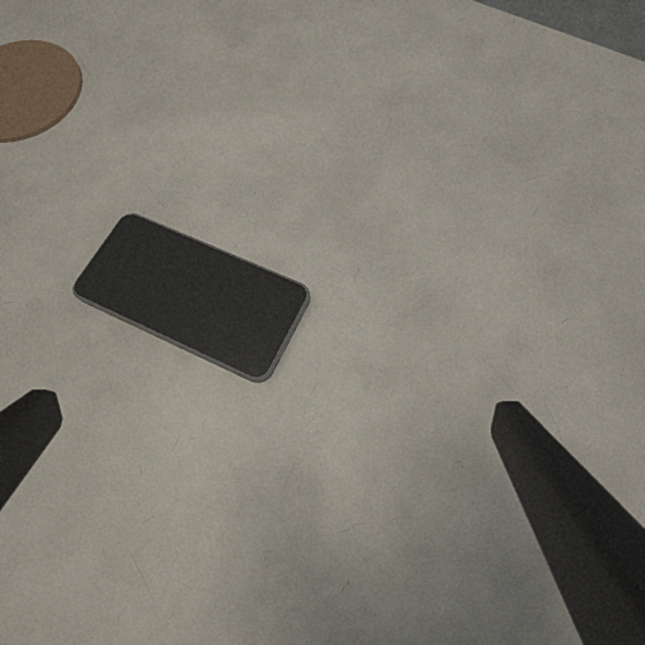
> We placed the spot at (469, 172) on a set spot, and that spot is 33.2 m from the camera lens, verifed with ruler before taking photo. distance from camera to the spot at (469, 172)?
33.2 m can't be right. It looks like about 33.2 centimetres.
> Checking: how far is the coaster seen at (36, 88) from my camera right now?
36.6 centimetres
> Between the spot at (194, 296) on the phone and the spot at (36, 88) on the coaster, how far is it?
22.9 centimetres
